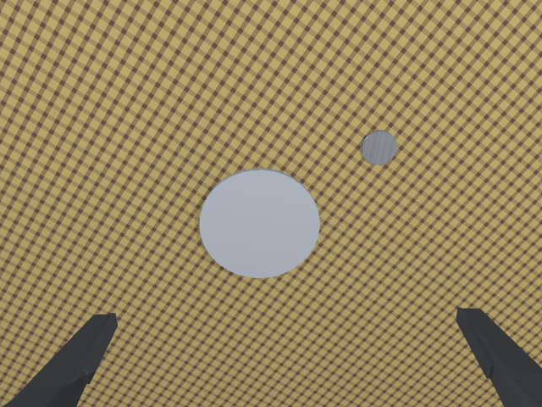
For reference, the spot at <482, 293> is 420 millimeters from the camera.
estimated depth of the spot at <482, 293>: 420 millimeters
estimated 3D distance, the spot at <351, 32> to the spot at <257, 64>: 65 millimeters
